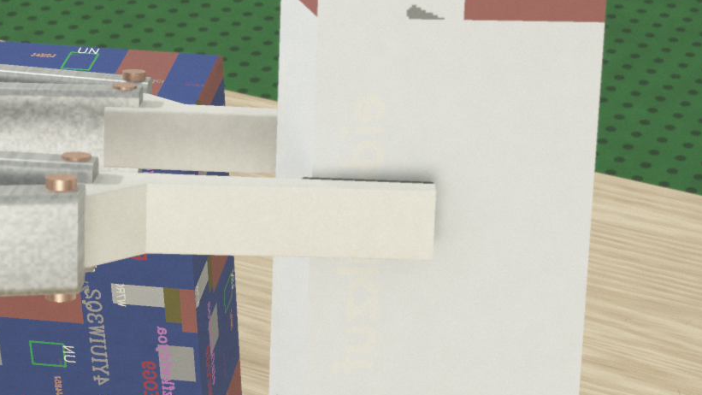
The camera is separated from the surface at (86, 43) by 2655 mm.
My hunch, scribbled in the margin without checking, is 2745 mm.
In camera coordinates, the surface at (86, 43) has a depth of 2655 mm.
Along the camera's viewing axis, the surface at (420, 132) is 293 mm out.
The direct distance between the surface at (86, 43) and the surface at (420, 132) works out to 2403 mm.
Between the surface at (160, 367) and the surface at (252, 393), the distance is 182 mm.
